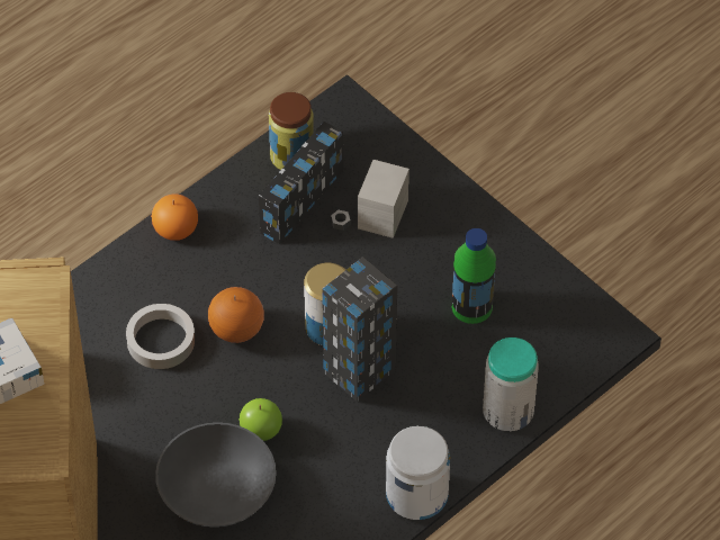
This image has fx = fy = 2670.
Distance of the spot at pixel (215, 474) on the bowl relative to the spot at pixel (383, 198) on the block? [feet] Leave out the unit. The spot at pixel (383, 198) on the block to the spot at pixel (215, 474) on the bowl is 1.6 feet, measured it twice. 1.6
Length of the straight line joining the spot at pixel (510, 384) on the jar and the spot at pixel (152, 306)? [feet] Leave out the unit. 1.8
